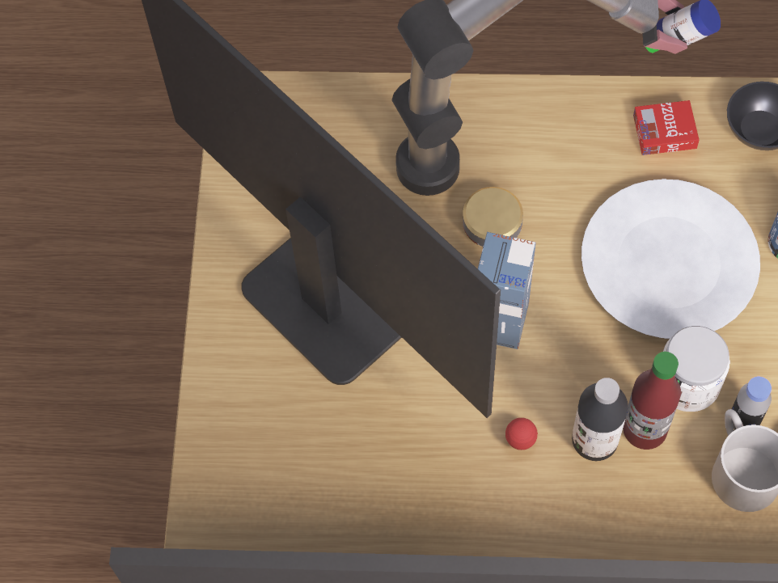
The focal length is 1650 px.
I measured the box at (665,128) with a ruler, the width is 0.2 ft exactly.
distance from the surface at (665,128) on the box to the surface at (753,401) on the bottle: 1.1 ft
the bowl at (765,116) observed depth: 5.7 ft
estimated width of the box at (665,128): 0.2 ft
